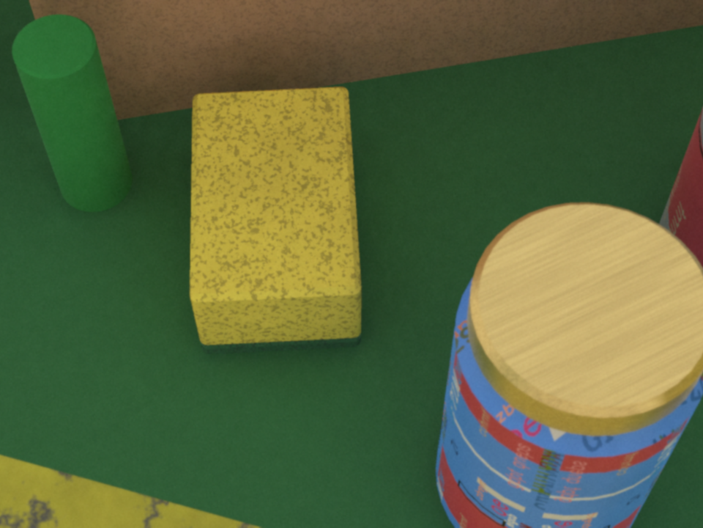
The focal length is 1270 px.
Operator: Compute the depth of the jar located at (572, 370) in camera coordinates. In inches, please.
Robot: Along the camera's viewing axis, the jar located at (572, 370) is 12.1 inches out.
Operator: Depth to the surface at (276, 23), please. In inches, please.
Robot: The distance from the camera to the surface at (276, 23) is 18.5 inches.
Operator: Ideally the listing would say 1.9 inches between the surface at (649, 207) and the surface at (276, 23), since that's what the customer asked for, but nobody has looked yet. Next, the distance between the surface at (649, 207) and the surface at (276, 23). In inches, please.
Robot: The Euclidean distance from the surface at (649, 207) to the surface at (276, 23) measures 6.1 inches.
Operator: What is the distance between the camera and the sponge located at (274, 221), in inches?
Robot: The camera sees the sponge located at (274, 221) at a depth of 16.8 inches.
